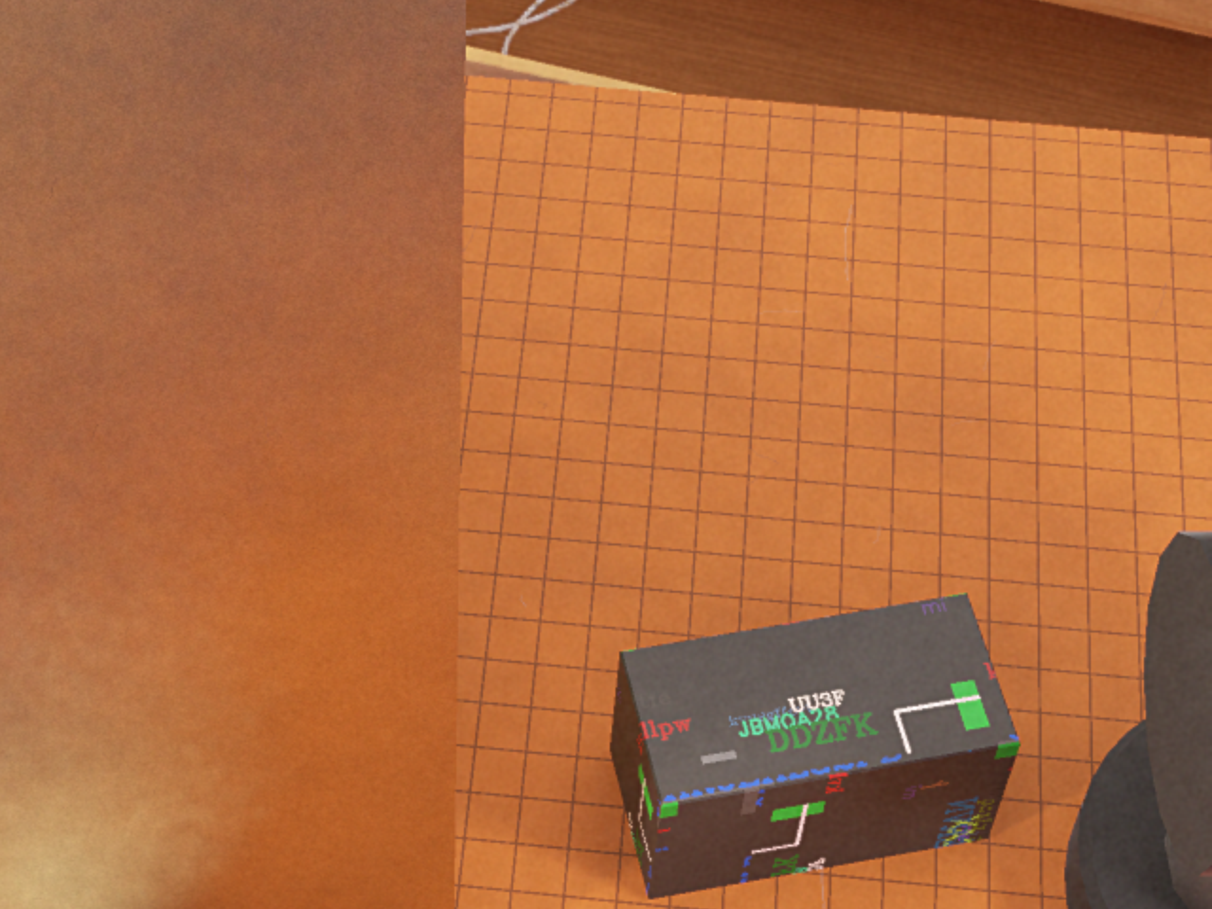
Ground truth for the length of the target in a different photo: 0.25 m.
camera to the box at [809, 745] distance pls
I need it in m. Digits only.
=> 0.994
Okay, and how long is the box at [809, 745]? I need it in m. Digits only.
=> 0.144
